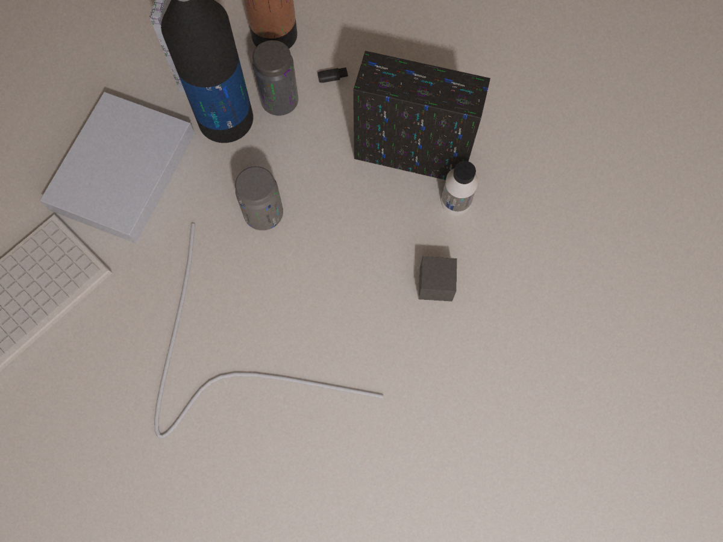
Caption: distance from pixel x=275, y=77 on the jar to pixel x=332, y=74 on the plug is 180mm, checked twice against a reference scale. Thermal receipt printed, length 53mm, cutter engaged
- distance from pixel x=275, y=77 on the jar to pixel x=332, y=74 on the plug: 180mm
